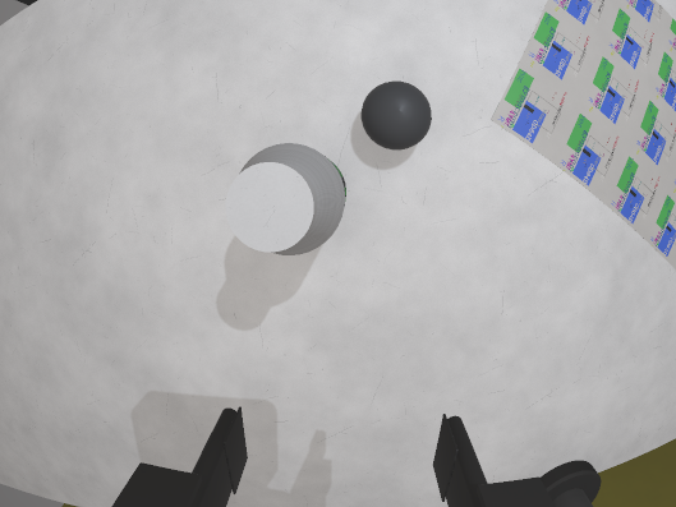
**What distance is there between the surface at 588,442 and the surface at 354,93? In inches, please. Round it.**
15in.

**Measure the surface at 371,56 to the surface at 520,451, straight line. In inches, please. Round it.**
14in.

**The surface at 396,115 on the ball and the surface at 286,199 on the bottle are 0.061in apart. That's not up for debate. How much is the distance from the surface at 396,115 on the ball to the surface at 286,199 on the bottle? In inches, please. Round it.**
About 4in, going by the photo. Is 0.061in a typo?

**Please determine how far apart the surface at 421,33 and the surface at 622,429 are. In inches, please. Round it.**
16in.

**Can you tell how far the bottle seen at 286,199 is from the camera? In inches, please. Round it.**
5in.

